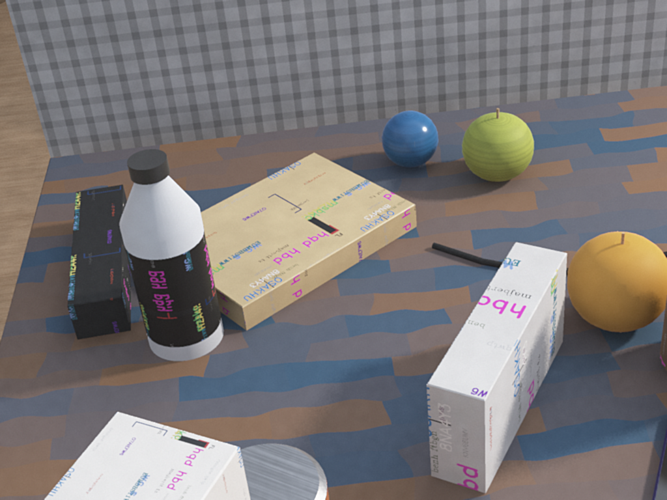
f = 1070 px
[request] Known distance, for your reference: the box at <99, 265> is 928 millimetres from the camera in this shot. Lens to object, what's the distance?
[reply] 928 millimetres
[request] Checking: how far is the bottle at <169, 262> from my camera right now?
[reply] 815 millimetres
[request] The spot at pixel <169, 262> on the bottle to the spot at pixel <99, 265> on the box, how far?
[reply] 138 millimetres
